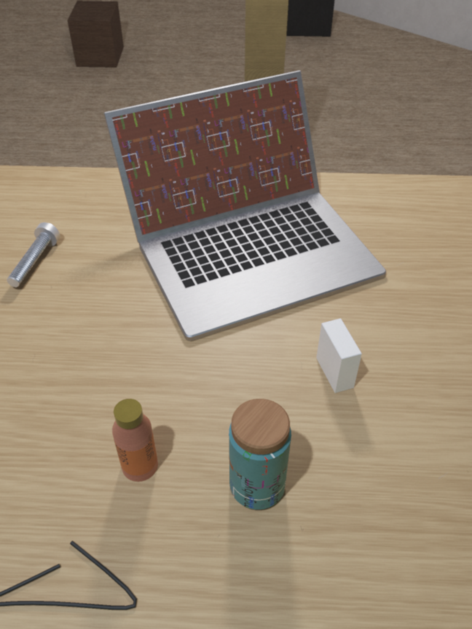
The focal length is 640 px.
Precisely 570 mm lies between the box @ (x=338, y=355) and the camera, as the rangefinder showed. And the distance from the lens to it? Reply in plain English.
Along the camera's viewing axis, the box @ (x=338, y=355) is 570 mm out.
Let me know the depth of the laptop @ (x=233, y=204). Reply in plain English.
The distance from the camera to the laptop @ (x=233, y=204) is 764 mm.
